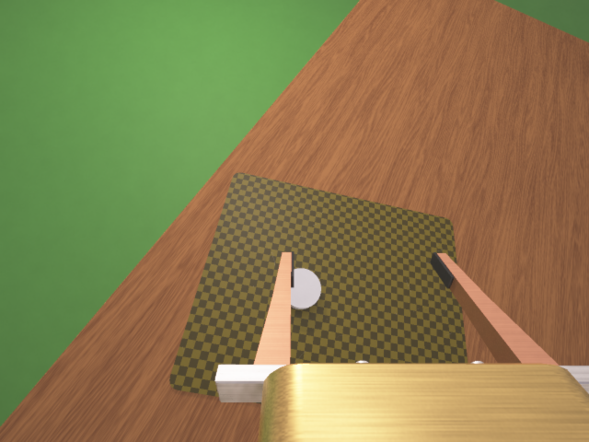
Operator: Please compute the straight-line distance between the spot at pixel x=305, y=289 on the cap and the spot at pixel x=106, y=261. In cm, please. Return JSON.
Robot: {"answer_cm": 94.5}
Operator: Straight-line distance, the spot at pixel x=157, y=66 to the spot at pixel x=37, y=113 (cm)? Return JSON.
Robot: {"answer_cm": 59.5}
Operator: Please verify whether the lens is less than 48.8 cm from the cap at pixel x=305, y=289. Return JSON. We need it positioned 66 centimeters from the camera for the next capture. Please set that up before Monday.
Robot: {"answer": true}
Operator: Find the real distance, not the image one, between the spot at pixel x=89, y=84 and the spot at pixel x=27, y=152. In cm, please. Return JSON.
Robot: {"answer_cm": 44.8}
